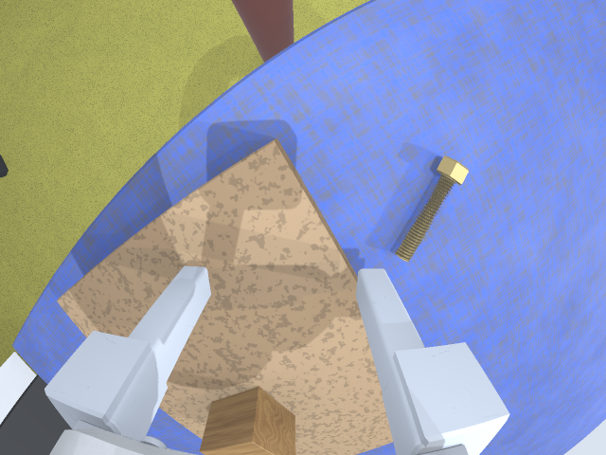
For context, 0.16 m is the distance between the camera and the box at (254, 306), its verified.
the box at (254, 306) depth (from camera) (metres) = 0.16
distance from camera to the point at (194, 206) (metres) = 0.139
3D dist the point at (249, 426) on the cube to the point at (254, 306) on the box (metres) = 0.083
